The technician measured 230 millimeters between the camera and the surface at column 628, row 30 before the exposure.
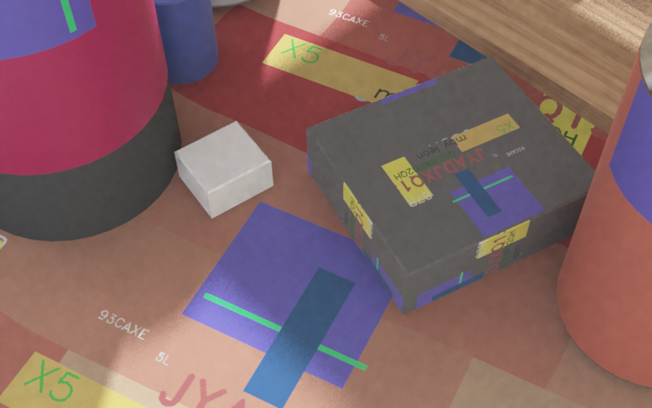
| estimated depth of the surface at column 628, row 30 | 230 millimeters |
